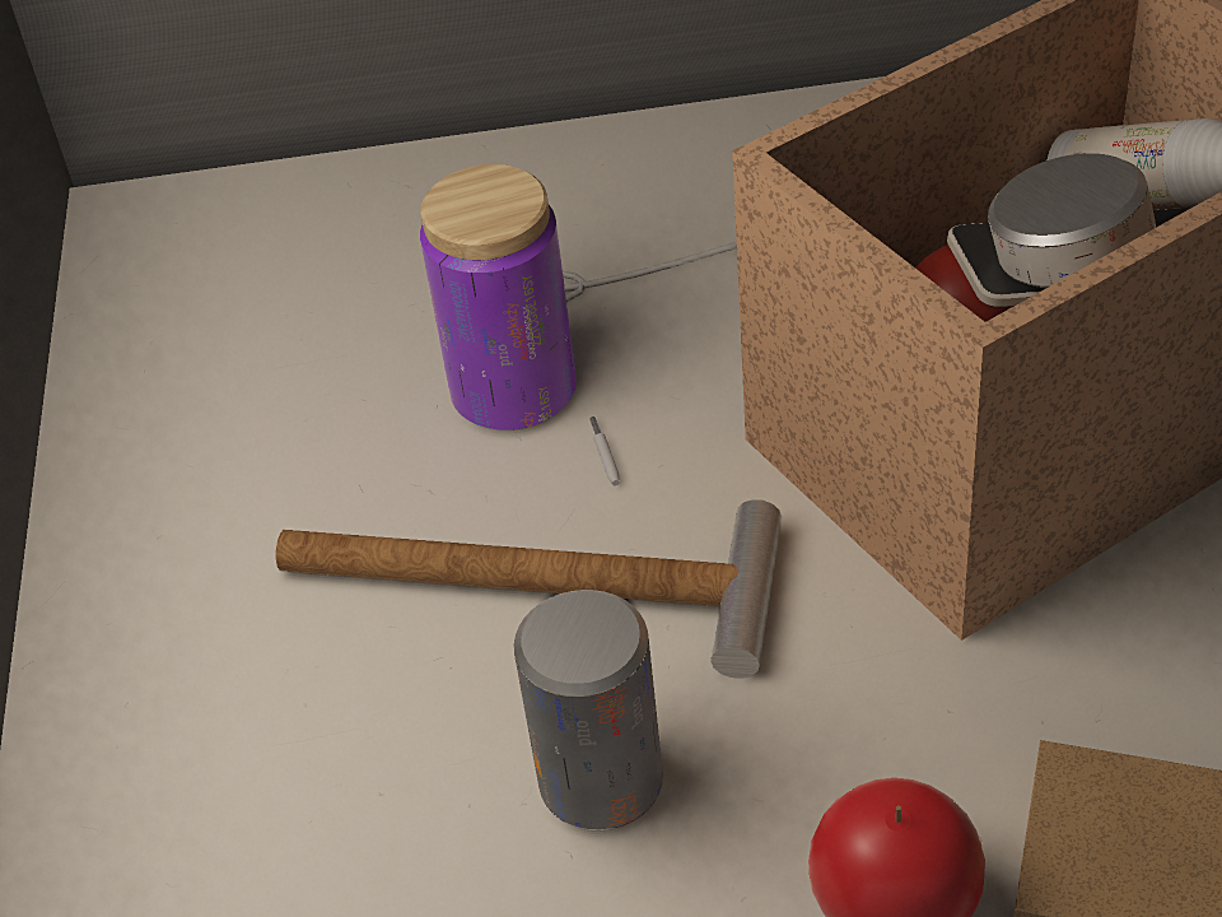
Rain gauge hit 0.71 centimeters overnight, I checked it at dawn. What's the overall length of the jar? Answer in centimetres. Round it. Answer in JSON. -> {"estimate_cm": 16}
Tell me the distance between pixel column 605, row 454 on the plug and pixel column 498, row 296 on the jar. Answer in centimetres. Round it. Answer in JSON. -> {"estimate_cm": 12}
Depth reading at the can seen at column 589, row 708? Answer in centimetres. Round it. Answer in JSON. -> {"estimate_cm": 95}
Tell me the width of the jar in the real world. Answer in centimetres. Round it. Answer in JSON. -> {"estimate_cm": 8}
